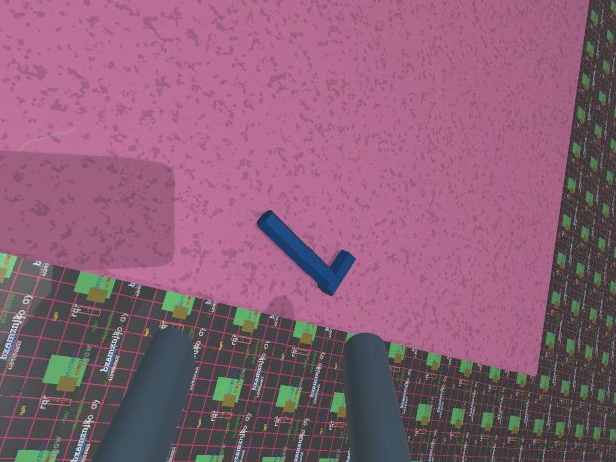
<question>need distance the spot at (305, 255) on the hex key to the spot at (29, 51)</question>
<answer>About 12.8 cm</answer>
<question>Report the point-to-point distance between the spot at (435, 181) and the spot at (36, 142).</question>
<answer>About 20.1 cm</answer>
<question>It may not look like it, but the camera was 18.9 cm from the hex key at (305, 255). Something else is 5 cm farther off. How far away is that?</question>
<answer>23.9 cm</answer>
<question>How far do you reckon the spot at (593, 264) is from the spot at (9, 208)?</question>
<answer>About 226.5 cm</answer>
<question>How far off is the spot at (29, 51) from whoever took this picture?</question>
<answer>About 14 cm</answer>
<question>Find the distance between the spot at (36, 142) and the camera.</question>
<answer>About 14.1 cm</answer>
